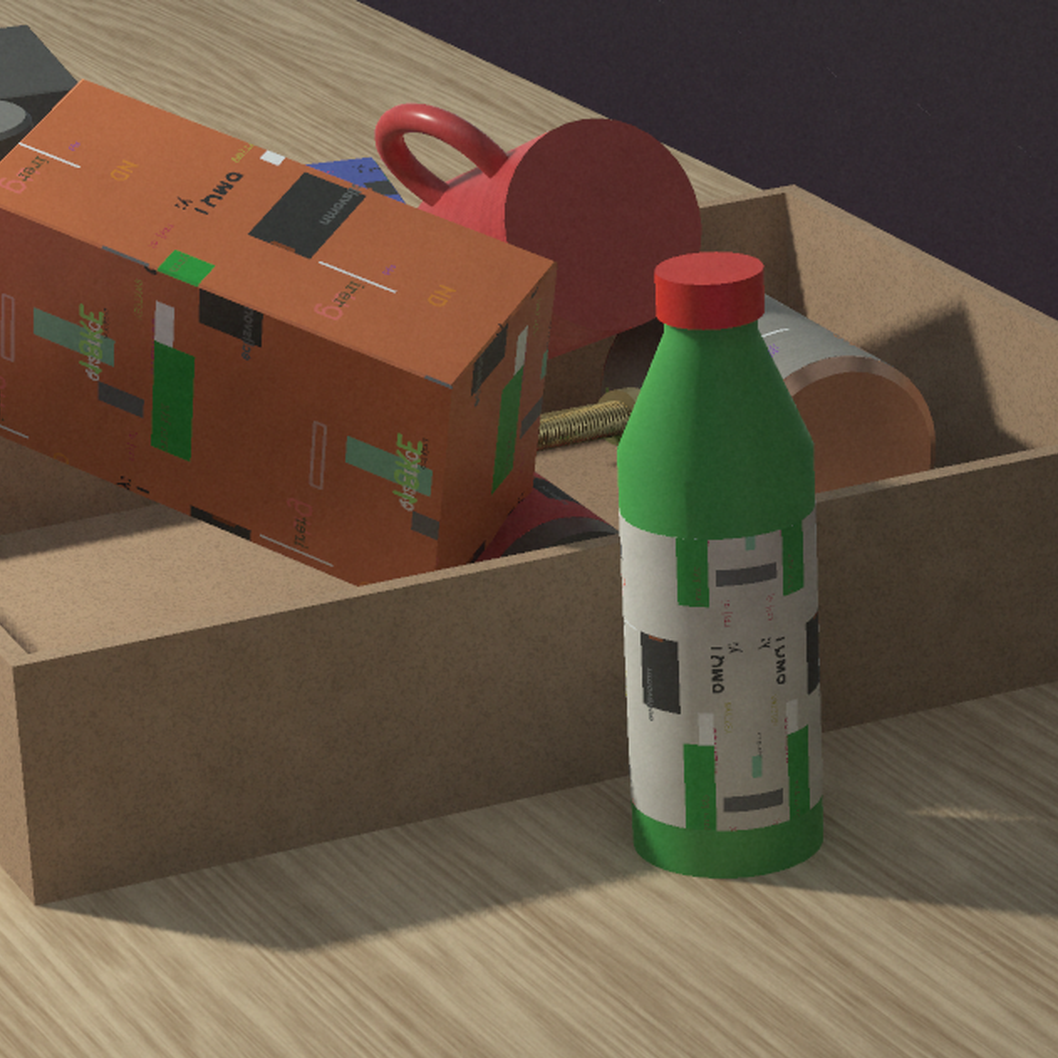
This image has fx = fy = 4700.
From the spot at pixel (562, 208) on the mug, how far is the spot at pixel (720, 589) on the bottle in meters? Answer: about 0.28 m
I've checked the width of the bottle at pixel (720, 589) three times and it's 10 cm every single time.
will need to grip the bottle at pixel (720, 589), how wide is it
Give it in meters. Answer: 0.1 m
